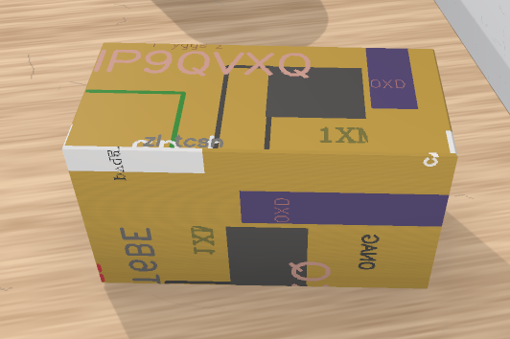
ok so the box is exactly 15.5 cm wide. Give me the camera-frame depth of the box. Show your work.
Actual span: about 15.5 cm (from the question)
Opposite edges: (65, 161), (454, 169)
Apparent span = sqrt((454 - 65)^2 + (169 - 161)^2) = 389 px
Focal length: about 700 px
Distance = focal length * actual span / apparent span = 700 * 15.5 / 389 = 27.9 cm
